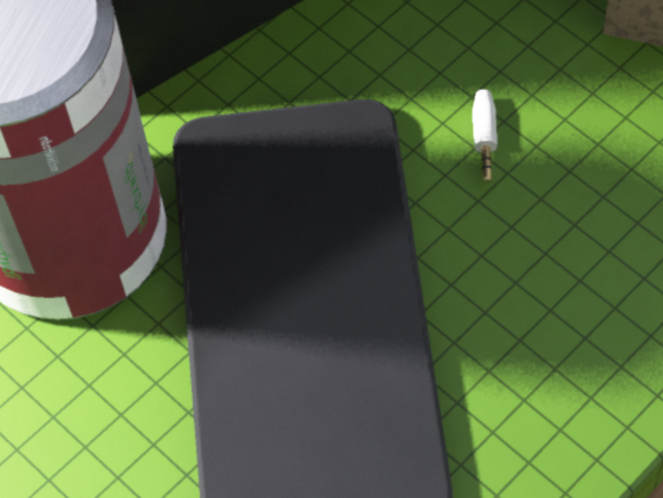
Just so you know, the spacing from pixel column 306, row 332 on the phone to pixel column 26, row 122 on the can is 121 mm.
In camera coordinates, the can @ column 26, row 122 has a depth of 445 mm.
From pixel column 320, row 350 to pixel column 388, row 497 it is 52 mm.
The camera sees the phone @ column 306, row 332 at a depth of 525 mm.
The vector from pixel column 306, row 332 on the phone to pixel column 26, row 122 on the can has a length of 121 mm.
